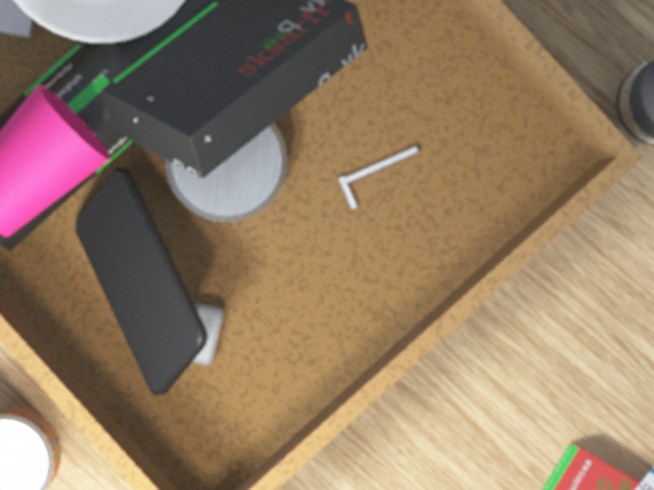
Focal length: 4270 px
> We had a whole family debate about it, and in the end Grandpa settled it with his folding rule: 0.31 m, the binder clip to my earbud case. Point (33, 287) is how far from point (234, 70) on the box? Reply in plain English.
Measured in 3D, the distance from point (234, 70) on the box to point (33, 287) is 0.27 m.
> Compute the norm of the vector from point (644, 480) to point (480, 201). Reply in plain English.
In the real scene, point (644, 480) and point (480, 201) are separated by 0.23 m, point to point.
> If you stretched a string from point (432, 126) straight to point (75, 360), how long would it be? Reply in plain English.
Straight-line distance, point (432, 126) to point (75, 360): 0.3 m.
